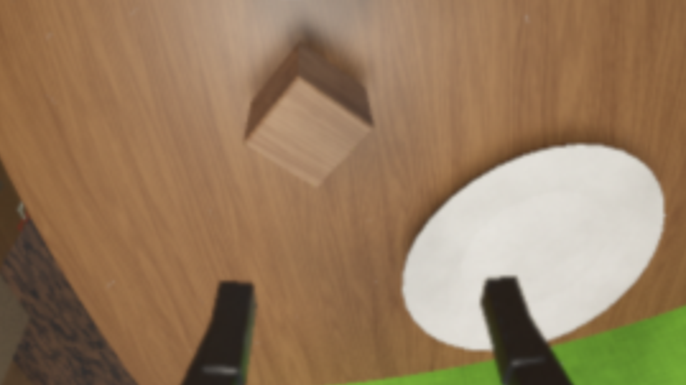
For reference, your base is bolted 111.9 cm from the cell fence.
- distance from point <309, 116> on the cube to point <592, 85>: 18 cm.
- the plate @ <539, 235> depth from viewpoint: 37.6 cm.
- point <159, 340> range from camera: 43.3 cm.
